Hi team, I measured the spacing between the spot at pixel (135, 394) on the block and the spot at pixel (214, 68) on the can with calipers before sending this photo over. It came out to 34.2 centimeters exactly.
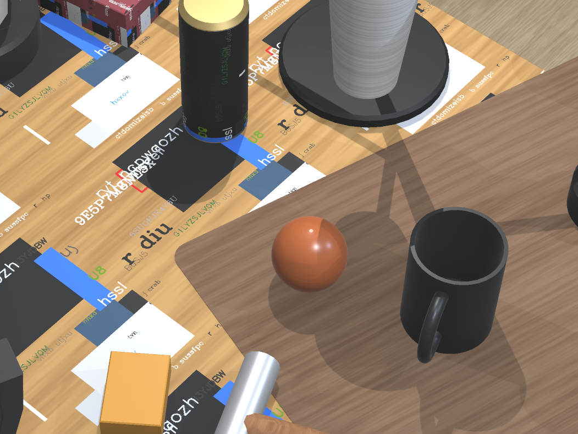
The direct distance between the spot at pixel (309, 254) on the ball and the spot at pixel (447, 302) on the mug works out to 14.1 centimeters.
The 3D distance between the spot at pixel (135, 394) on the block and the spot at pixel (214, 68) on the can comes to 34.2 centimeters.
